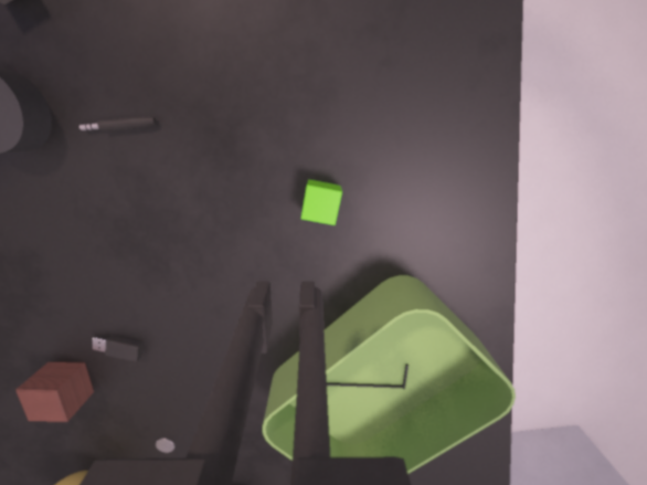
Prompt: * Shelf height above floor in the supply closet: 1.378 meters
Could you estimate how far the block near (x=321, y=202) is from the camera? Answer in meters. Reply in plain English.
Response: Depth: 0.2 meters.

